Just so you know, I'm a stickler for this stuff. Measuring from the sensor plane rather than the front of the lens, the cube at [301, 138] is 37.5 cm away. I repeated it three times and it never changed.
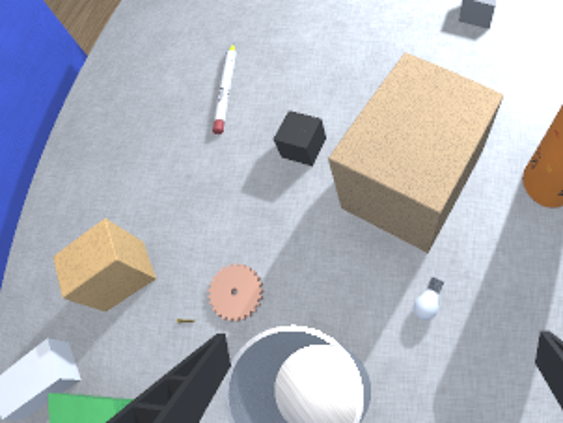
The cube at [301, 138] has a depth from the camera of 37.5 cm.
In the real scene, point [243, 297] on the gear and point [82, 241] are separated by 15.5 cm, point to point.
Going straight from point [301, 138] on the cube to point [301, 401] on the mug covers 22.6 cm.
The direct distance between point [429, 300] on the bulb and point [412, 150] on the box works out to 11.9 cm.
